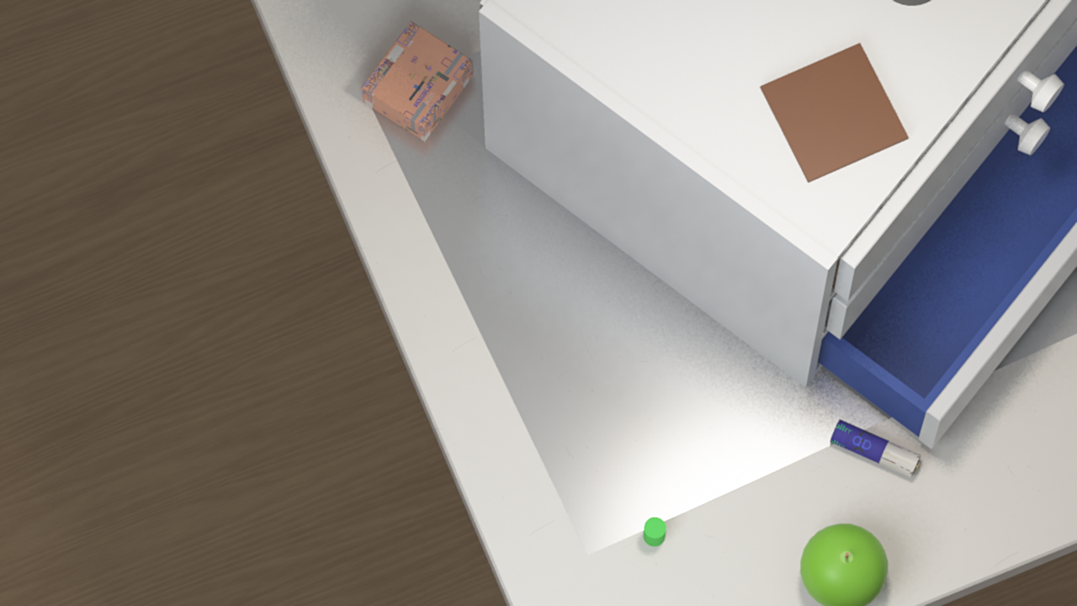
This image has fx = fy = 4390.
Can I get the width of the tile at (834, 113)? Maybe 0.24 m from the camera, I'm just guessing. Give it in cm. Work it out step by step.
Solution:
Distance from the camera: about 298.1 cm
Endpoints: (785, 136), (883, 87)
Apparent size = sqrt((883 - 785)^2 + (136 - 87)^2) = 110 px
Real size = distance from the camera * apparent size / focal length = 298.1 * 110 / 4390 = 7.5 cm
